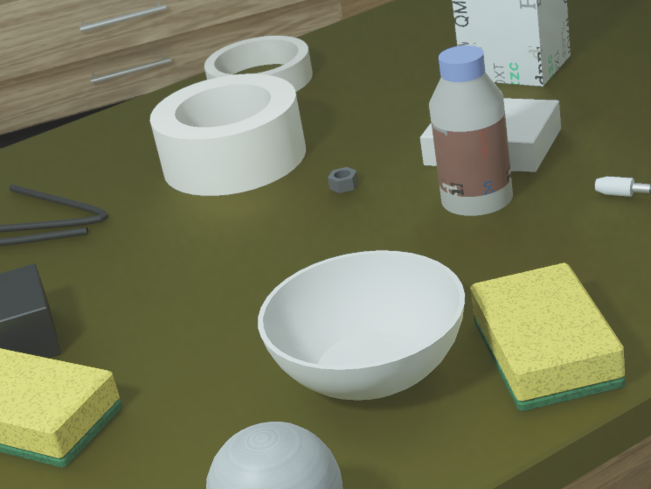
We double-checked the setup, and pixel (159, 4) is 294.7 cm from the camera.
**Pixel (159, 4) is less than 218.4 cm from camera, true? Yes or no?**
No.

